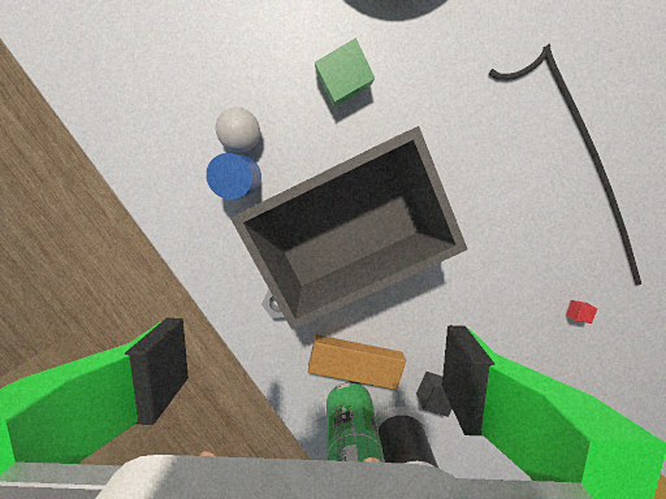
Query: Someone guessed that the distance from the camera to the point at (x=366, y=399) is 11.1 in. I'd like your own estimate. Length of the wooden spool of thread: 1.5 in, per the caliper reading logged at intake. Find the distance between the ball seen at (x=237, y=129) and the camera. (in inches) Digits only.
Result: 11.8
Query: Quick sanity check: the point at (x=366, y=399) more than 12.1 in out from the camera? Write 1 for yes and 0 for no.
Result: 1
